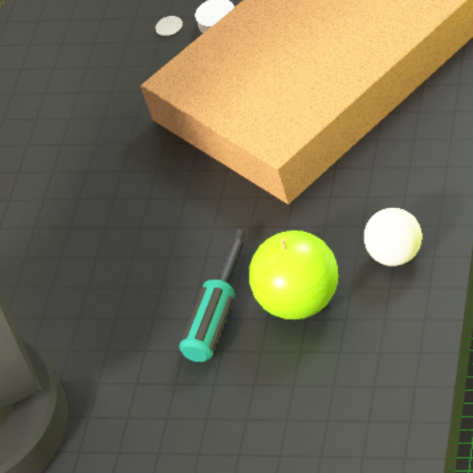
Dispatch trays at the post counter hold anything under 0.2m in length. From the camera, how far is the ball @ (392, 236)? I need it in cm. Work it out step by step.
True size ≈ 4.1 cm
Opposite edges: (365, 237), (420, 237)
Size in pixels = 420 - 365 = 55 px
Focal length ≈ 1960 px
Distance = focal length · true size / size in pixels = 1960 · 4.1 / 55 = 146.1 cm
